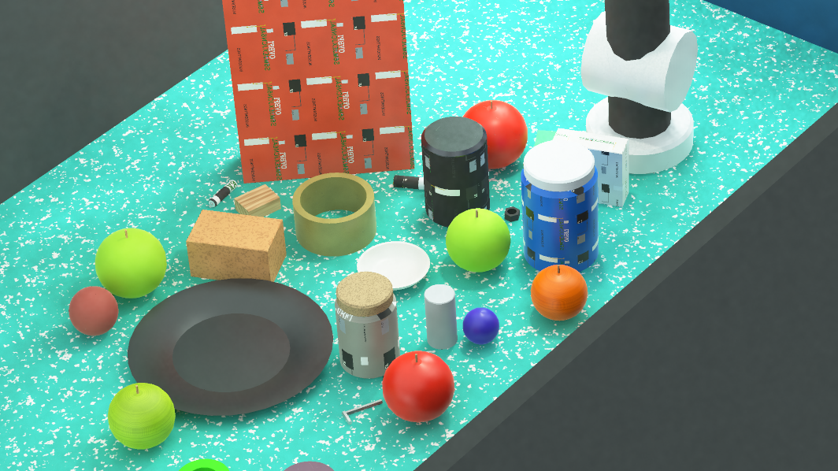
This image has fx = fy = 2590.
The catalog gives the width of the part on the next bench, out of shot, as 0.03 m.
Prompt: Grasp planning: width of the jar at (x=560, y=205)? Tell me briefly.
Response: Looks like 0.08 m.

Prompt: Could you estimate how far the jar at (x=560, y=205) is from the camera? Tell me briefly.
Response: Its depth is about 2.81 m.

